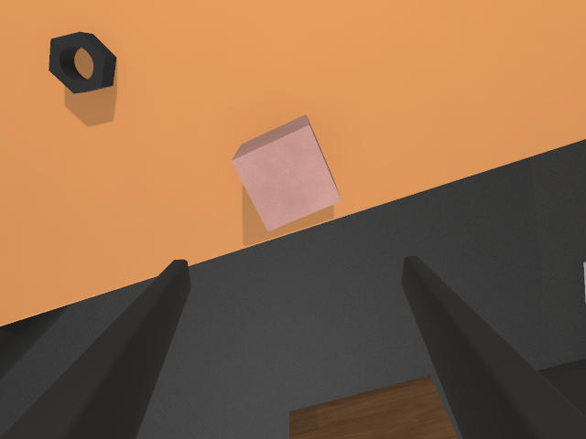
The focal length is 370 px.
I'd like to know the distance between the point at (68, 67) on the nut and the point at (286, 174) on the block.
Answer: Straight-line distance, the point at (68, 67) on the nut to the point at (286, 174) on the block: 156 mm.
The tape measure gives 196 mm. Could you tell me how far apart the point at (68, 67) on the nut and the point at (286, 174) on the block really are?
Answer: The segment joining the point at (68, 67) on the nut and the point at (286, 174) on the block has a length of 196 mm.
